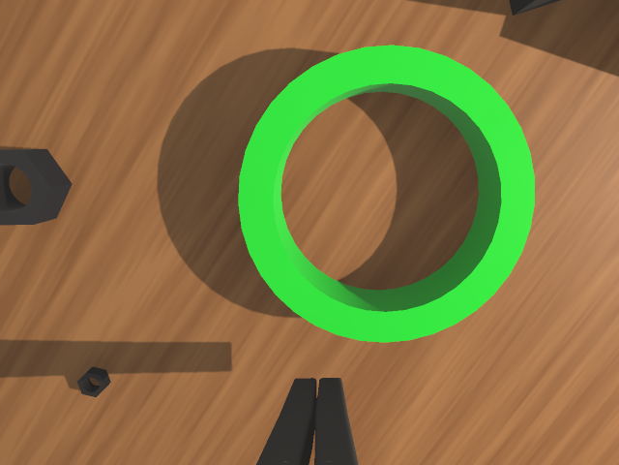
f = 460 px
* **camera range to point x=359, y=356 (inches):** 7.4
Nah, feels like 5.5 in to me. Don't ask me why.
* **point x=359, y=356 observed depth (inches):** 7.4
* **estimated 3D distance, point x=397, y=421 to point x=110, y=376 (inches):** 4.7
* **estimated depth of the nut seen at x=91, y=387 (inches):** 7.6
